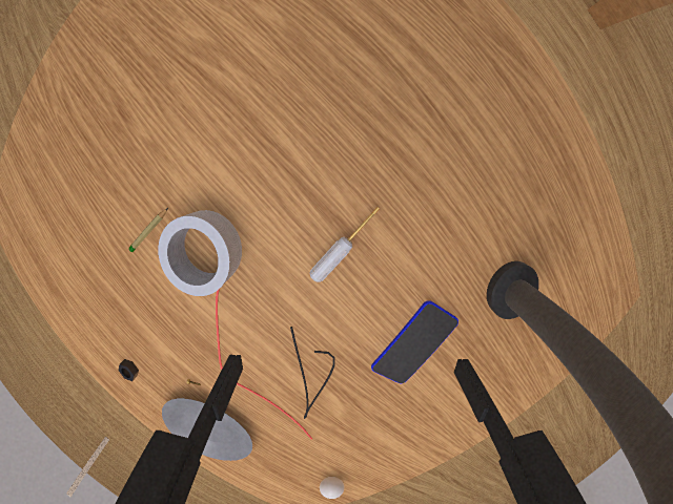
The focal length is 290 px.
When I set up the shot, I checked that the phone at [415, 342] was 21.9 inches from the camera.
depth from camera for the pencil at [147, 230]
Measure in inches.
19.5 inches

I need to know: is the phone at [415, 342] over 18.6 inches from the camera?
yes

